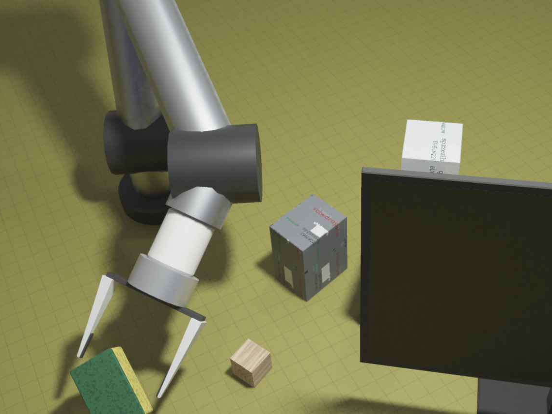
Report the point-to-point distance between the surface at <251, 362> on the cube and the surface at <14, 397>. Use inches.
12.7
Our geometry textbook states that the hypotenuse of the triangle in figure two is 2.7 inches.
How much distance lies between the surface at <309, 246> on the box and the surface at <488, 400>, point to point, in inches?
11.6
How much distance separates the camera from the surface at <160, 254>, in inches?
36.5
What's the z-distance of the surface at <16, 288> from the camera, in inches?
45.7
